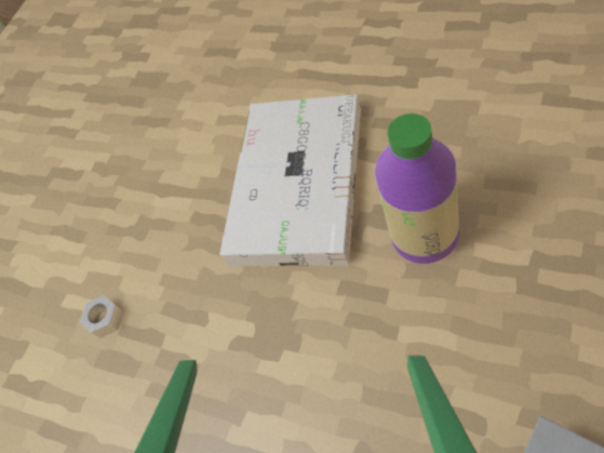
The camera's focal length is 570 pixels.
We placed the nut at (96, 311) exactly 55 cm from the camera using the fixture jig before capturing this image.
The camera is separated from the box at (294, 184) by 54.4 cm.
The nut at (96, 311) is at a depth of 55 cm.
